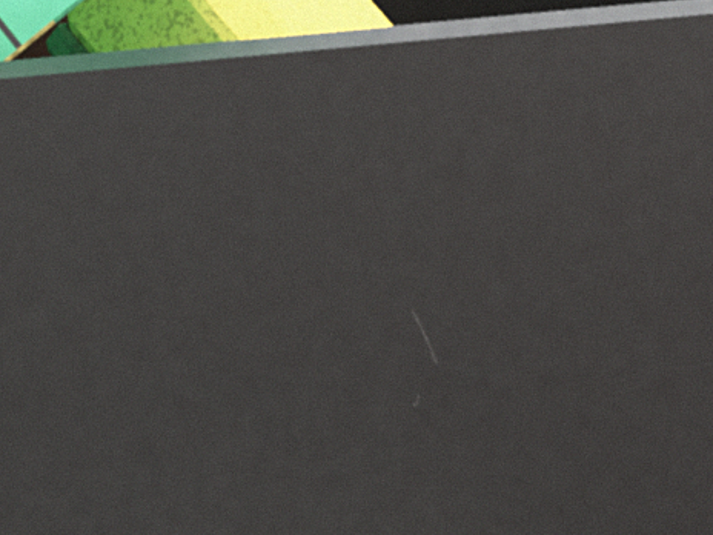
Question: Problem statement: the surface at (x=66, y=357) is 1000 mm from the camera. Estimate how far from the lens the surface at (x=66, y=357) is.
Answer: 1000 mm

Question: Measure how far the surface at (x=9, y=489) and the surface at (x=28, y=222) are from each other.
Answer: about 46 mm

